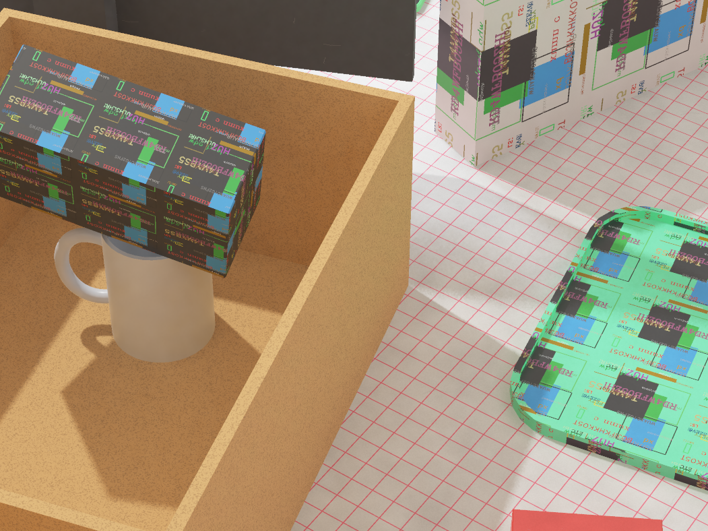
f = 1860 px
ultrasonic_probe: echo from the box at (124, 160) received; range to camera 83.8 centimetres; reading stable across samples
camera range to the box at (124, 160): 83.8 centimetres
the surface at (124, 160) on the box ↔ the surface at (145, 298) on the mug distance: 9.5 centimetres
